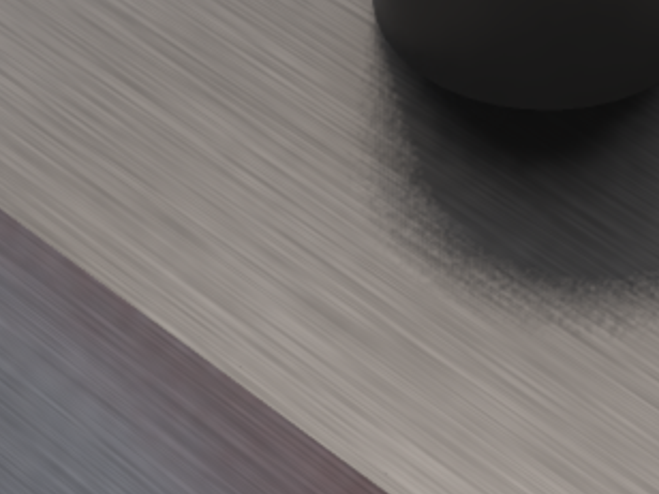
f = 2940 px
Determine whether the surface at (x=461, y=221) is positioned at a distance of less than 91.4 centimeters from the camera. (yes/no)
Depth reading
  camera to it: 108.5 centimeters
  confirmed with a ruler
no

